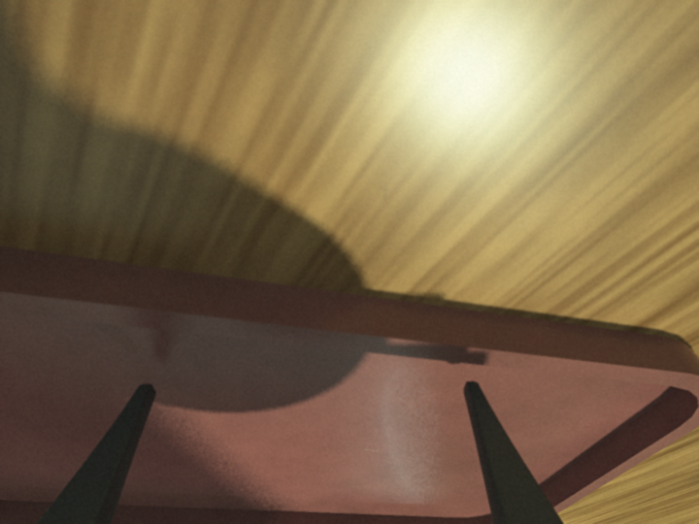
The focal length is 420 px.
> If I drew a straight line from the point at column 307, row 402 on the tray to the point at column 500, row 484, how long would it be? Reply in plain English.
I get 0.063 metres.
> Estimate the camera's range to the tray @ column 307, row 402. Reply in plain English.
The tray @ column 307, row 402 sits about 0.136 metres away.
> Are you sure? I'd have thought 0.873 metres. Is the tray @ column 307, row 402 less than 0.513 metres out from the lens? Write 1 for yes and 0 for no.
1
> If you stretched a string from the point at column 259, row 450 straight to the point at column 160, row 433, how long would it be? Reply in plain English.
Roughly 0.036 metres in a straight line.
